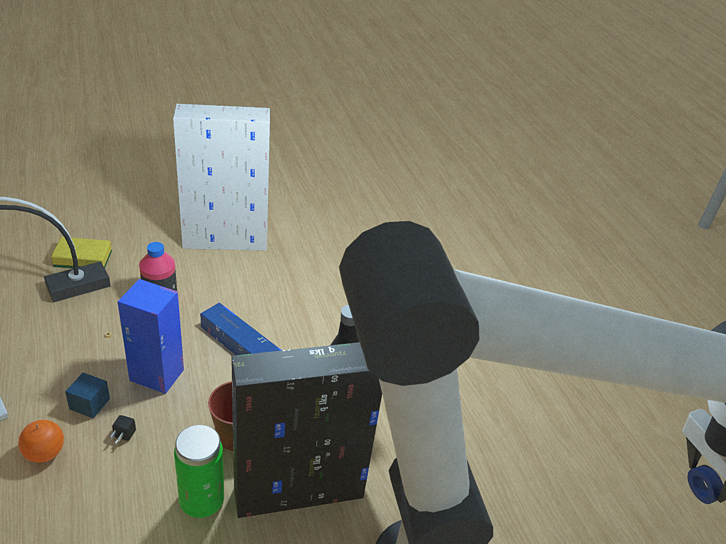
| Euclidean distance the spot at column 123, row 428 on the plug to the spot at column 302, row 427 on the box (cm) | 34.4 |
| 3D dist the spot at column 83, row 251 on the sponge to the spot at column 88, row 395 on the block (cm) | 39.7 |
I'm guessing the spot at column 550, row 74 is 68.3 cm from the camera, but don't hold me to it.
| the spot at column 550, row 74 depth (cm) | 244.8 |
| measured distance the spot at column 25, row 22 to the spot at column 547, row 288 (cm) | 186.1 |
